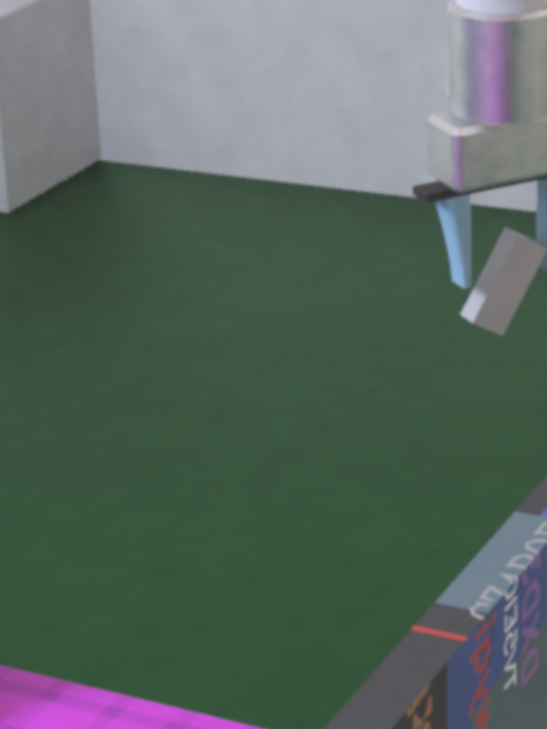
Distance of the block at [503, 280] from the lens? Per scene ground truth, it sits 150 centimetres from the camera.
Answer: 150 centimetres
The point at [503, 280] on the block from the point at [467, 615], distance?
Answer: ~72 centimetres
